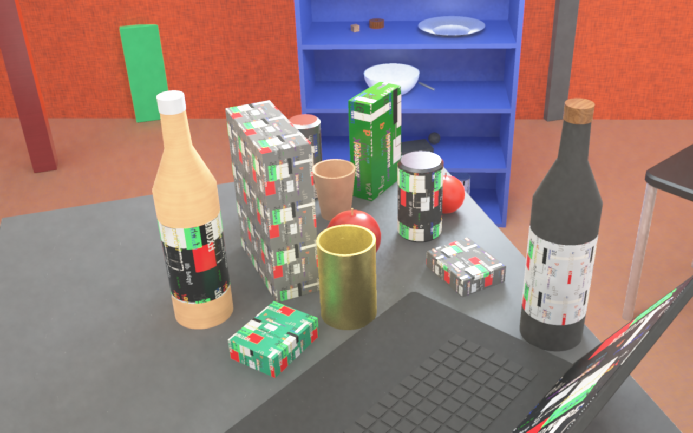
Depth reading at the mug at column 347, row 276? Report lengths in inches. 36 inches.
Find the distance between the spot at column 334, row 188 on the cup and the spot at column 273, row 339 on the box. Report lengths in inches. 13 inches.
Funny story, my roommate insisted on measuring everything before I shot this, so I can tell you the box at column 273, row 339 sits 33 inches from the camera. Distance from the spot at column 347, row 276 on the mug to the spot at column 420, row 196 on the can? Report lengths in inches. 8 inches.
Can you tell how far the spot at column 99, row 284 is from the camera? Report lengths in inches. 39 inches.
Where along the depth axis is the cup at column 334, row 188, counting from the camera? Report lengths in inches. 42 inches.
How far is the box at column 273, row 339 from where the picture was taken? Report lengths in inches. 33 inches.
